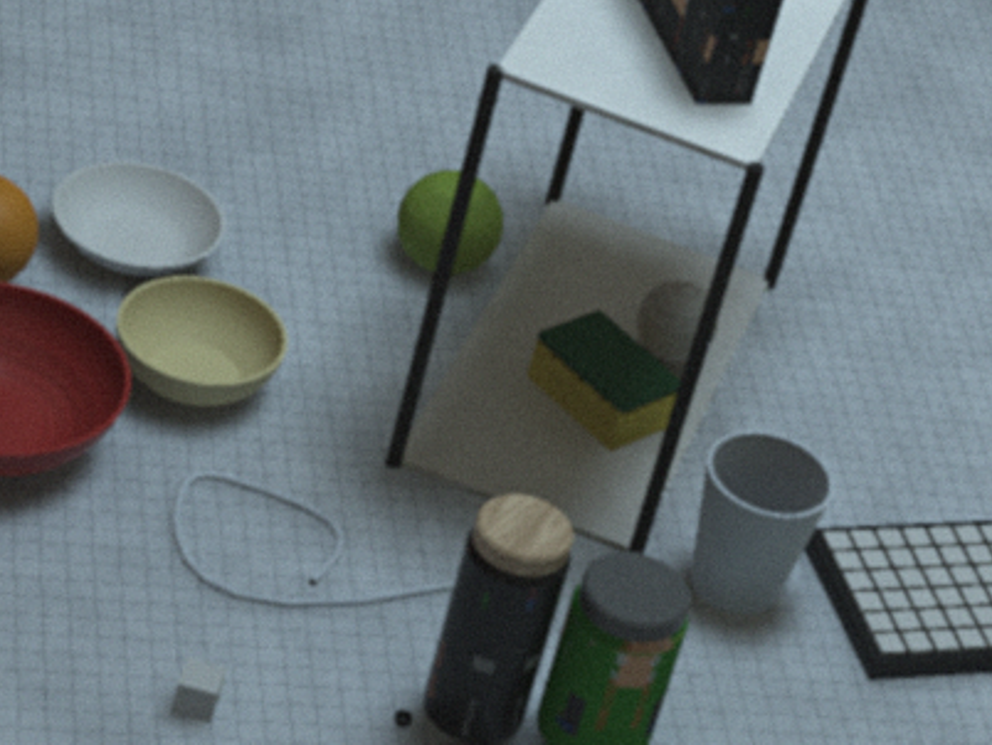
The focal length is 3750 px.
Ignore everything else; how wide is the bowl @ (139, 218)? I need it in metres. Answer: Around 0.11 m.
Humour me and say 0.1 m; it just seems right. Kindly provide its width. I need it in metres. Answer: Around 0.11 m.
